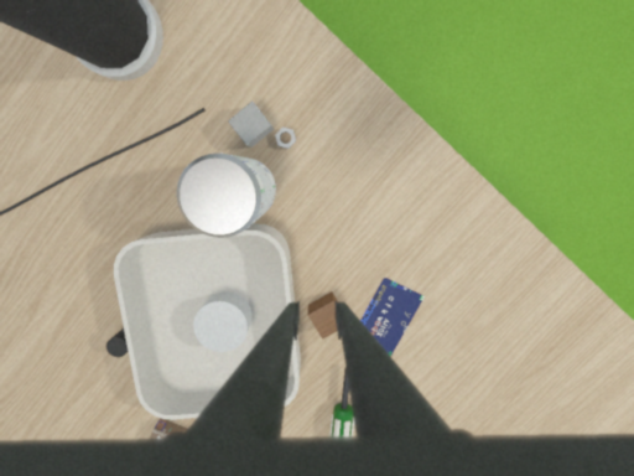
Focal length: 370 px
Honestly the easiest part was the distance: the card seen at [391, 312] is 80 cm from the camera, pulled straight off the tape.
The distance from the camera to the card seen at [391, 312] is 80 cm.
